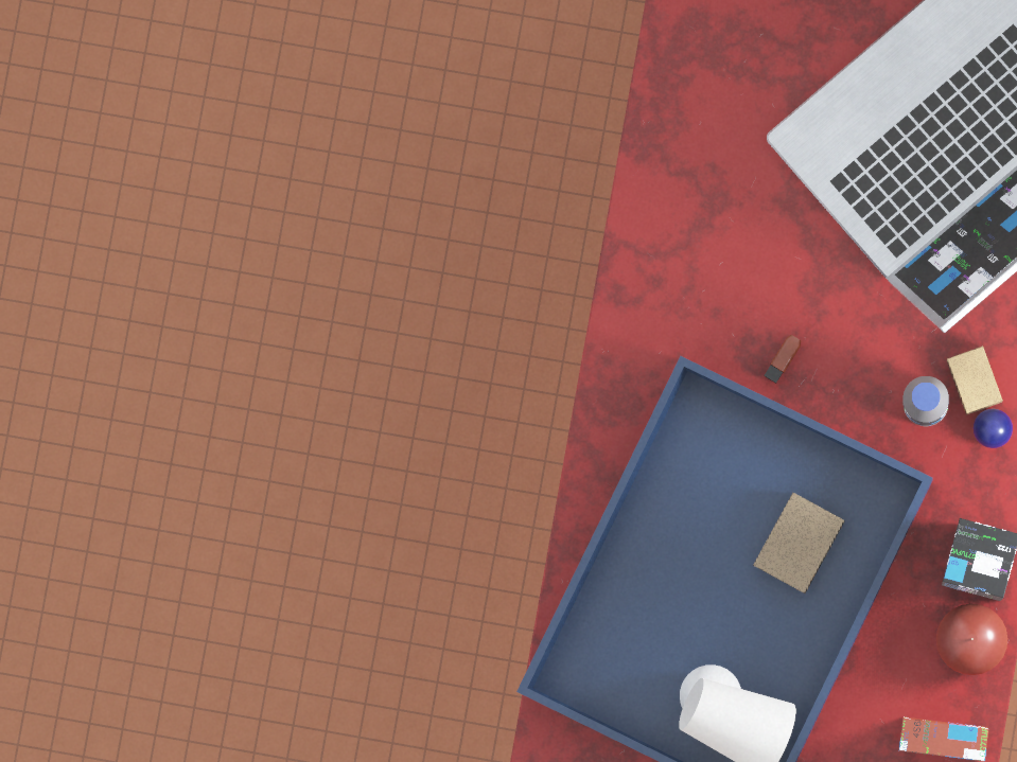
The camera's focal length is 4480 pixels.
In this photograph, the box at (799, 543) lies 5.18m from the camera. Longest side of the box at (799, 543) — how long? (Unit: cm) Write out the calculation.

Distance from the camera ≈ 518.0 cm, as given
Edge pixels: (779, 579), (818, 507)
Size in the image = √((818 - 779)² + (579 - 507)²) = 82 px
True size = distance from the camera · size in the image / focal length = 518.0 · 82 / 4480 = 9.5 cm
